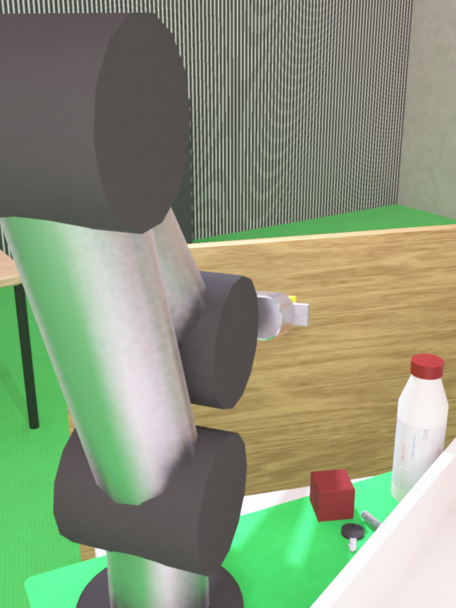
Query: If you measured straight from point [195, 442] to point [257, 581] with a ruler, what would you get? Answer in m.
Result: About 0.206 m apart.
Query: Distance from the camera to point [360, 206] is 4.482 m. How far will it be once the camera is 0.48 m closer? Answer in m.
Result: Going by the figure you gave, it's 4.002 m.
